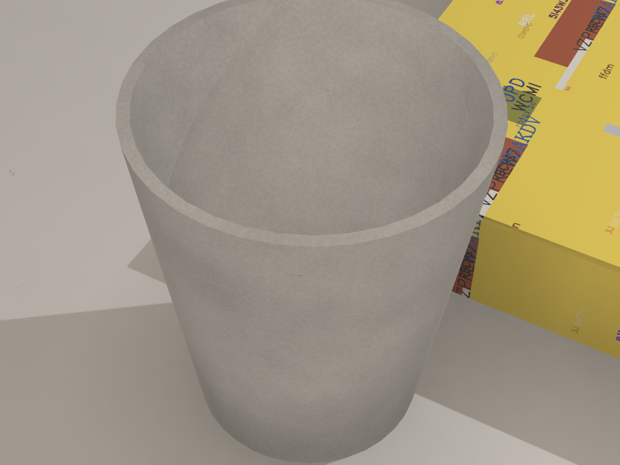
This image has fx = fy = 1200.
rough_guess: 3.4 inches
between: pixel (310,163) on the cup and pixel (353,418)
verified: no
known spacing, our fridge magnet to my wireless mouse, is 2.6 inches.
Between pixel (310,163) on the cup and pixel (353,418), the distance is 2.7 inches.
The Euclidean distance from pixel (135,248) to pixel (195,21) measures 3.9 inches.
